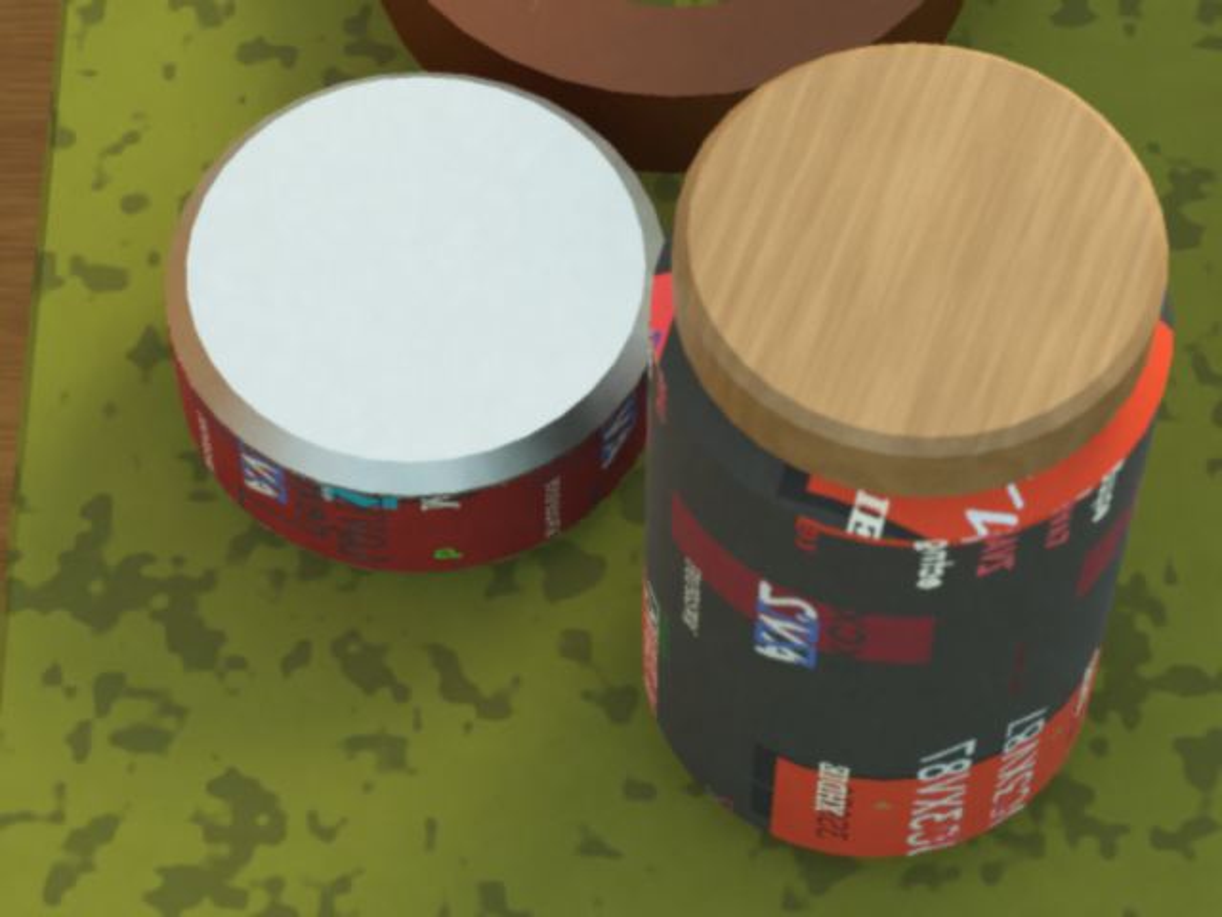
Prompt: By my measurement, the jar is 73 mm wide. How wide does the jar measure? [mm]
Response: Measured across, the jar comes to 73 mm.

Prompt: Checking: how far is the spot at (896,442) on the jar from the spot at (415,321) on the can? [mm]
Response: Measured point to point, the spot at (896,442) on the jar and the spot at (415,321) on the can are 143 mm apart.

